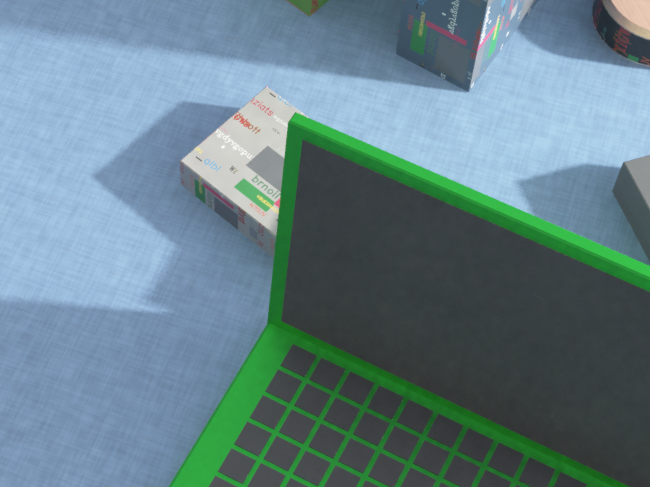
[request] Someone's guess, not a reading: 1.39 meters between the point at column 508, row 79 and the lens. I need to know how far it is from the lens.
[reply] about 1.01 meters
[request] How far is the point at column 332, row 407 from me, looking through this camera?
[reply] about 0.86 meters
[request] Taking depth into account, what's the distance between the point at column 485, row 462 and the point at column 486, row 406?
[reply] about 0.03 meters
